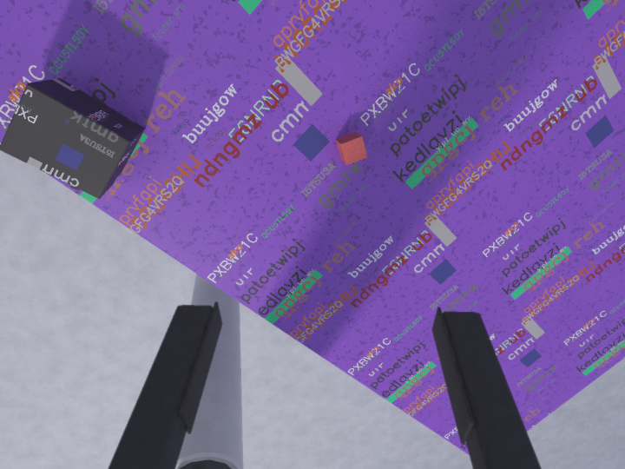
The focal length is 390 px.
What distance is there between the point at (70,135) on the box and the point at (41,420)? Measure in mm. Approximately 1678 millimetres.
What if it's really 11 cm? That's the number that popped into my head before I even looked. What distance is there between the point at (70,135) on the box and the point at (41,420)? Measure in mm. Roughly 1678 millimetres in a straight line.
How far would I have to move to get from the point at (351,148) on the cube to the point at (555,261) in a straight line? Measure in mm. Straight line: 275 millimetres.
